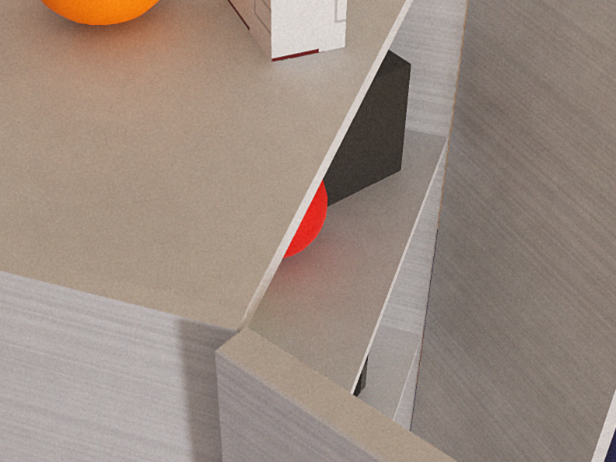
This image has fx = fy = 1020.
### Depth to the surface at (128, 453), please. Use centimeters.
38.6 cm

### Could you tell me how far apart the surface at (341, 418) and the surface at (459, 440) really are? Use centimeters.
64.6 cm

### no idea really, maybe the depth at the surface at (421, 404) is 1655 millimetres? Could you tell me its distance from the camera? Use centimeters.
96.3 cm

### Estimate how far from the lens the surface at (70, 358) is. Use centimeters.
35.8 cm

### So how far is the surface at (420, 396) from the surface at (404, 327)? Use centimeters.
8.9 cm

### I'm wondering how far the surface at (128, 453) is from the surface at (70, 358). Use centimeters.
5.1 cm

